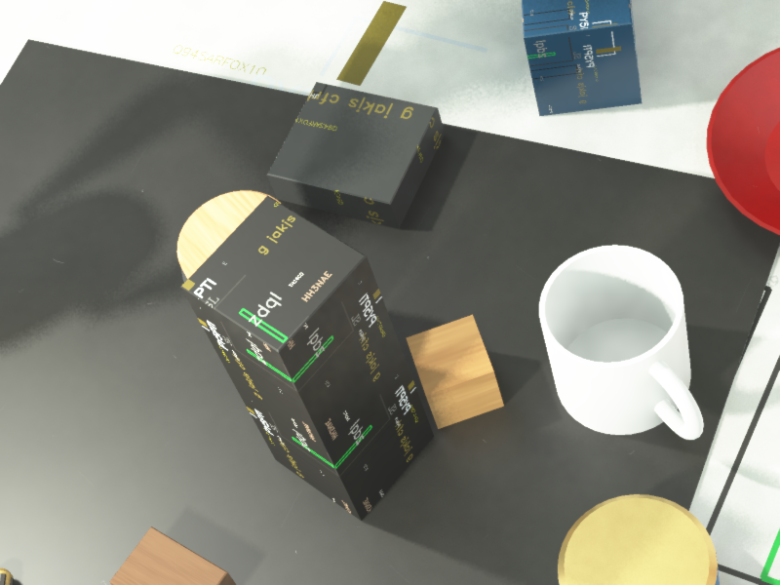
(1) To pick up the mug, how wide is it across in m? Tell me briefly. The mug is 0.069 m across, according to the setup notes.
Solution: 0.069 m wide.
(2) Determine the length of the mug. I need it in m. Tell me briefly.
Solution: 0.098 m end to end.
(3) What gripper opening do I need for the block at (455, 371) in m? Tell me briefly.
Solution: 0.037 m wide.
